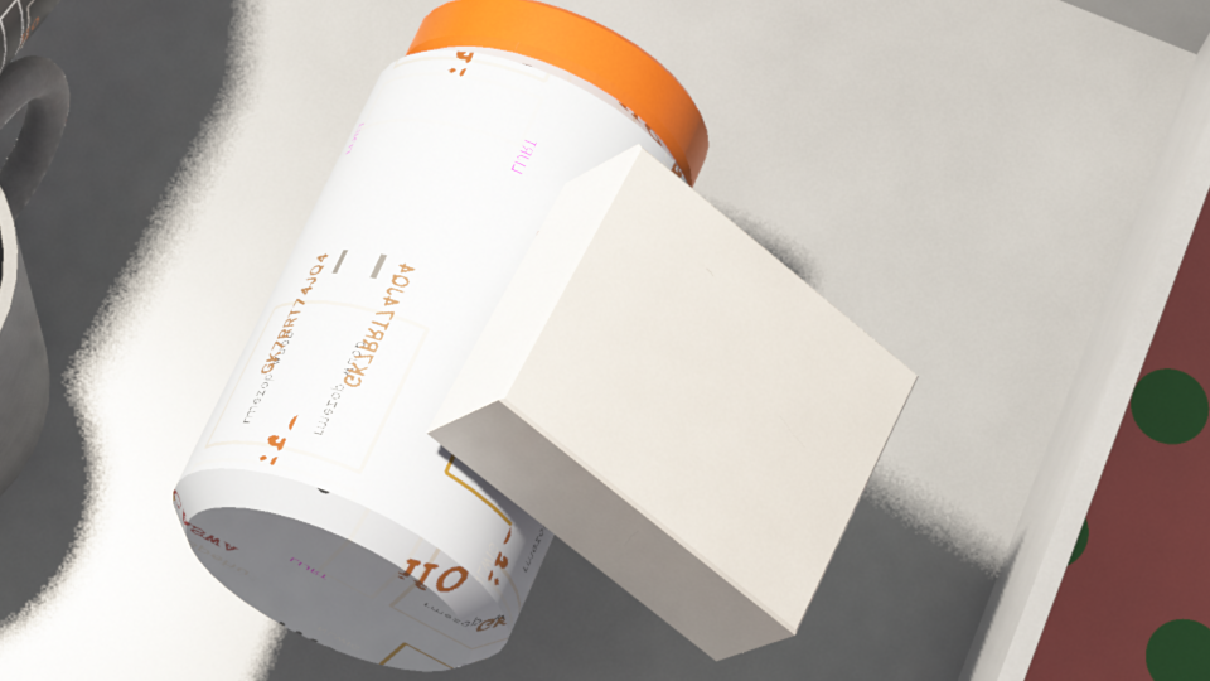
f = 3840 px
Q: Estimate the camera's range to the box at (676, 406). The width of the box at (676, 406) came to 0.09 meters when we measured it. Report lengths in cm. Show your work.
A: Actual size = 9.0 cm (given)
Endpoints: (515, 275), (843, 533)
Apparent size = √((843 - 515)² + (533 - 275)²) = 417 px
Depth = focal length × actual size / apparent size = 3840 × 9.0 / 417 = 82.9 cm
